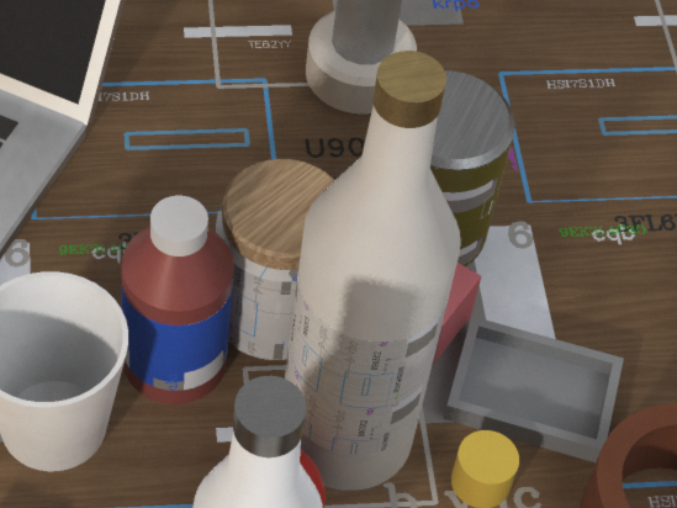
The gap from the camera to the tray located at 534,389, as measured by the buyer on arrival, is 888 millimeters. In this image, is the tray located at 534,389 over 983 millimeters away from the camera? No.
